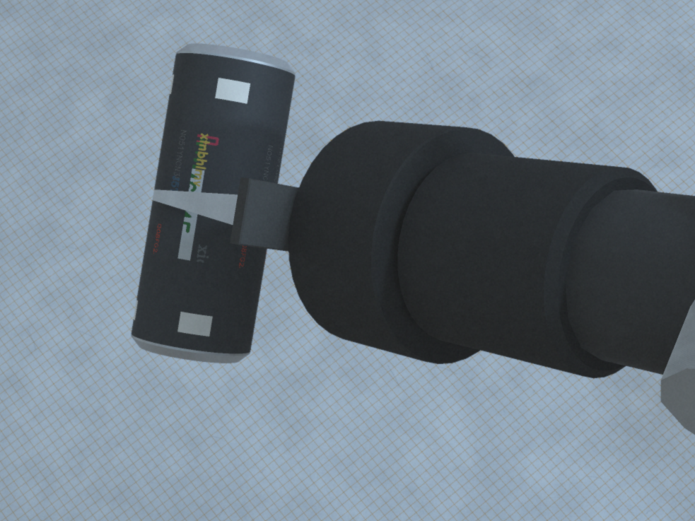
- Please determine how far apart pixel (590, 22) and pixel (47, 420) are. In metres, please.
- Approx. 0.894 metres
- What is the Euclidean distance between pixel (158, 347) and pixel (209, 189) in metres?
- Approx. 0.071 metres
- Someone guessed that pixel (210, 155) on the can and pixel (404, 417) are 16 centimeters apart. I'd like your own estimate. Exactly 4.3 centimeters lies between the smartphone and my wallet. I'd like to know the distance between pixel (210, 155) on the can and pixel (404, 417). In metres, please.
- Approx. 0.979 metres
